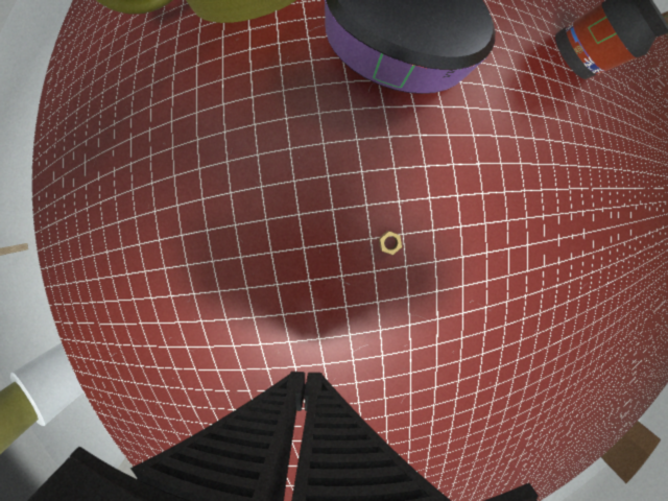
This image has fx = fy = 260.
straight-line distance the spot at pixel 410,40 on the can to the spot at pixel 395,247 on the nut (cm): 9.3
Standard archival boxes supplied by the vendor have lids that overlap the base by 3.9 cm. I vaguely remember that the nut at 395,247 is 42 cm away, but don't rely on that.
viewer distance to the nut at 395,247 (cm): 12.1
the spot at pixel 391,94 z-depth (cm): 11.3
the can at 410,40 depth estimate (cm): 7.7
